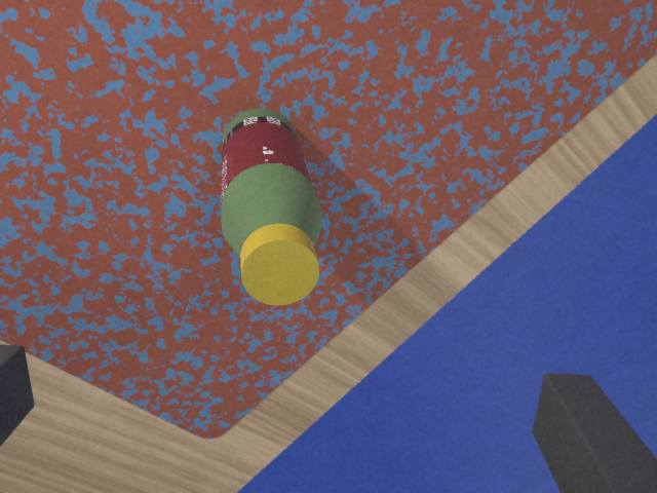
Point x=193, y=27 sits 29 cm from the camera.
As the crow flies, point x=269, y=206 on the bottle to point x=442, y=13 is 17 cm.
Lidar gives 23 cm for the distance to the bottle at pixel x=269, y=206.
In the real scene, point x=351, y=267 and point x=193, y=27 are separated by 19 cm, point to point.
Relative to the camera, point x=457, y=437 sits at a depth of 157 cm.
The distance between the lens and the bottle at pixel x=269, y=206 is 23 cm.
